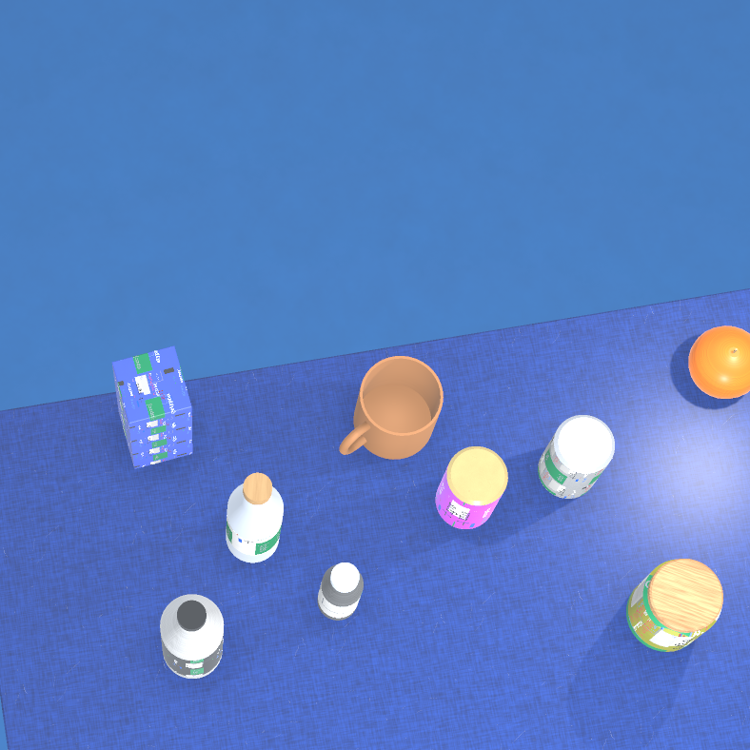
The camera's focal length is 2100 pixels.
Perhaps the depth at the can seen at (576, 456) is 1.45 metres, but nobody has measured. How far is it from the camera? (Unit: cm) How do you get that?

True span: about 6.4 cm
Edges: (551, 440), (600, 473)
Span in pixels = sqrt((600 - 551)^2 + (473 - 440)^2) = 59 px
Depth = focal length * true span / span in pixels = 2100 * 6.4 / 59 = 227.8 cm
